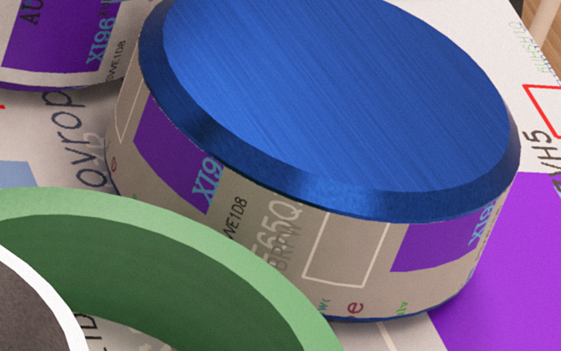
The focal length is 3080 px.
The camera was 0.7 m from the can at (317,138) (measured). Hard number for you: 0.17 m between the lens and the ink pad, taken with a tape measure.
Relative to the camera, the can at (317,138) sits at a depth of 0.7 m.
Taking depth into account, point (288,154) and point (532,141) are 0.13 m apart.
